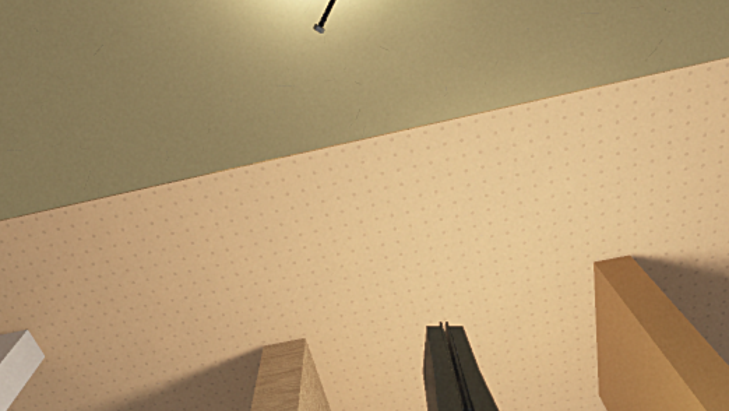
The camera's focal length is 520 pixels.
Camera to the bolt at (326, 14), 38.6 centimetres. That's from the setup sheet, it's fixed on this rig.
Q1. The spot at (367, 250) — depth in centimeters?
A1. 145.2 centimetres

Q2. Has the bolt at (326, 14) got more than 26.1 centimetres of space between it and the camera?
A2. yes

